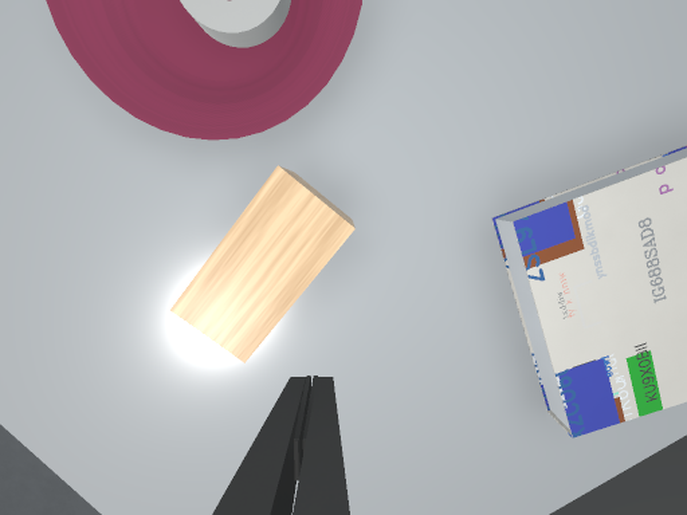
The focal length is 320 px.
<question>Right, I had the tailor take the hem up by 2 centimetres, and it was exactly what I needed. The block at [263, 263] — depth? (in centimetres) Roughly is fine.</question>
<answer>17 centimetres</answer>
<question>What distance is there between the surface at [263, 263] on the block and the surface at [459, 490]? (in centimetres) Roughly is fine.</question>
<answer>26 centimetres</answer>
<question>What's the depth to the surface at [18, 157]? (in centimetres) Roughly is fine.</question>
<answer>22 centimetres</answer>
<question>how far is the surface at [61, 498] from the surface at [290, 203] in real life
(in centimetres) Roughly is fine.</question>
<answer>204 centimetres</answer>
